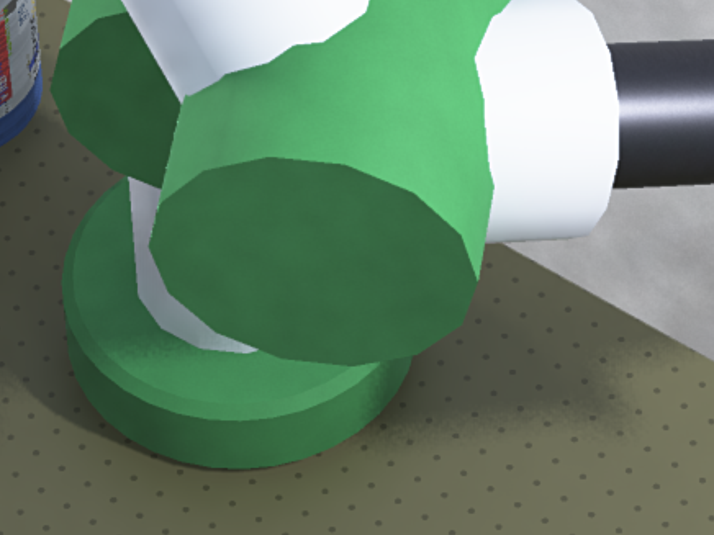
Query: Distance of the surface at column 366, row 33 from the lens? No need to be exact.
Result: about 1.3 m
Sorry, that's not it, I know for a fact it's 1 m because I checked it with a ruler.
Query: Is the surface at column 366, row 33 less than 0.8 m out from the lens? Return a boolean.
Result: false
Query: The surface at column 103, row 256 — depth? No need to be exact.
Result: about 1.2 m
